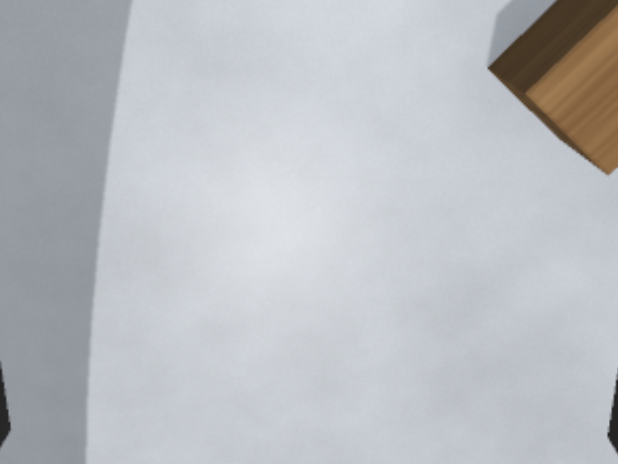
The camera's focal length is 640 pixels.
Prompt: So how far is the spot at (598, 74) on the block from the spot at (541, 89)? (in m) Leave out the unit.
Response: 0.015

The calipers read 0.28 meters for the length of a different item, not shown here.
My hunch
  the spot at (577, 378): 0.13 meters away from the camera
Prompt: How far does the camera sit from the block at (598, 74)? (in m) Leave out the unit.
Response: 0.165

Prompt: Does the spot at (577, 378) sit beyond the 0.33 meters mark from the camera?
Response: nope

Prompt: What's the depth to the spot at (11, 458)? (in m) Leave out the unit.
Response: 0.258

